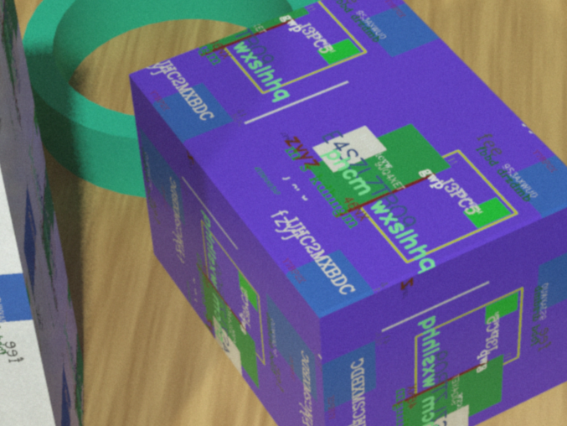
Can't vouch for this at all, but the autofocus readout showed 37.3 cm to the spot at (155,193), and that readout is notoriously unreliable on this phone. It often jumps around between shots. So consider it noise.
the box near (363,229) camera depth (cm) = 46
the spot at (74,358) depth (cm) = 50.4
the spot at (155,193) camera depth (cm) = 52.8
